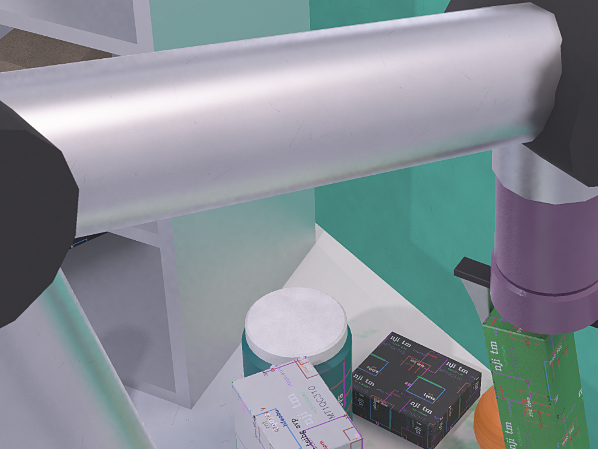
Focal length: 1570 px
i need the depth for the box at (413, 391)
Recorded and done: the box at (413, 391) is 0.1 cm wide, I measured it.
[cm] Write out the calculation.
0.1 cm can't be right, so I'll go by the picture.
Actual size: about 9.5 cm
Edge pixels: (360, 364), (462, 415)
Size in pixels = sqrt((462 - 360)^2 + (415 - 364)^2) = 114 px
Distance from the camera = focal length * actual size / size in pixels = 1570 * 9.5 / 114 = 130.8 cm
